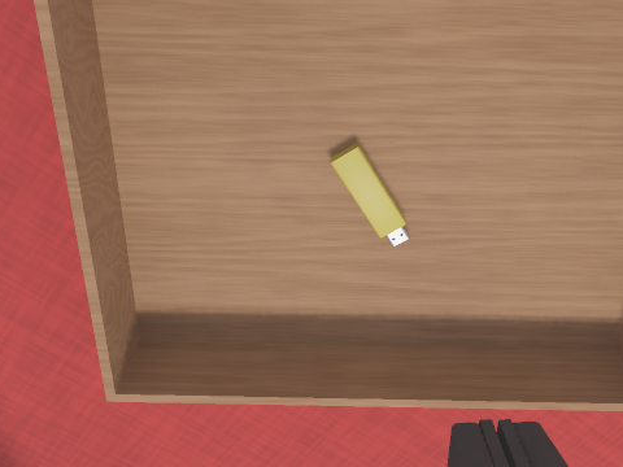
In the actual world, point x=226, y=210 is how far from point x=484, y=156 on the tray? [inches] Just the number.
4.1
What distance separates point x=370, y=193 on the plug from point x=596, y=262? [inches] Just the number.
4
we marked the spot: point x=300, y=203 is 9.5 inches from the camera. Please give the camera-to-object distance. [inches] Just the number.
9.5
